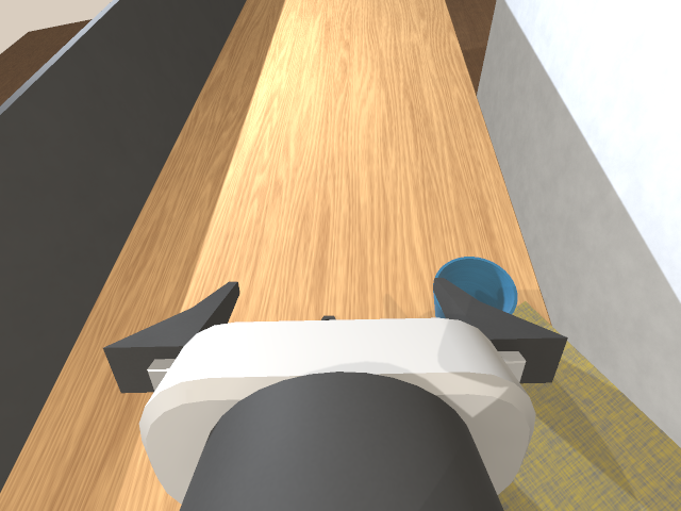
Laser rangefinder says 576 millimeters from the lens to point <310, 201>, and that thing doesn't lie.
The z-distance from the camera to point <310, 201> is 576 millimeters.
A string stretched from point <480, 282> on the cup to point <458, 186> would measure 229 millimeters.
